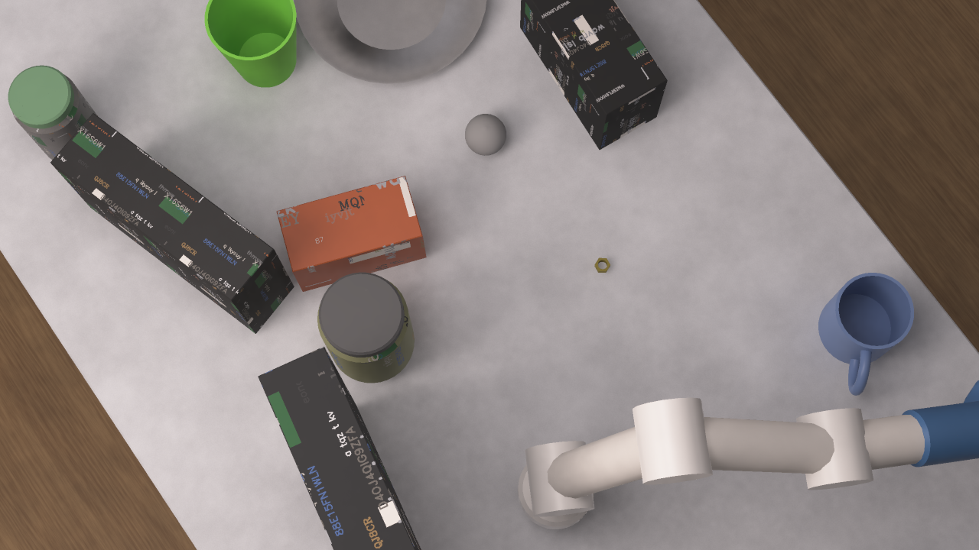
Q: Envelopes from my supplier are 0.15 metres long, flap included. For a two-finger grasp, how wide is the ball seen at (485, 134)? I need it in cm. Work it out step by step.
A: Depth ≈ 149.4 cm
Edge pixels: (470, 120), (500, 149)
Apparent size = √((500 - 470)² + (149 - 120)²) = 42 px
Focal length ≈ 1580 px
True size = depth · apparent size / focal length = 149.4 · 42 / 1580 = 4.0 cm
